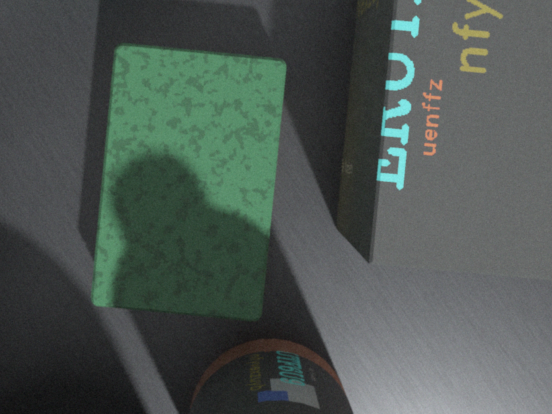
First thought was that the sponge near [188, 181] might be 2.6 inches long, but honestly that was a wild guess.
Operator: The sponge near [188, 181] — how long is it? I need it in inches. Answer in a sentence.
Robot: It measures roughly 3.5 inches.
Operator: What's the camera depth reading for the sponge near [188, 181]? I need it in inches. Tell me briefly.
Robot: Maybe 9.6 inches.
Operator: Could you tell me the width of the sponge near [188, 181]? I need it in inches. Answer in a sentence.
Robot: That'd be about 2.3 inches.
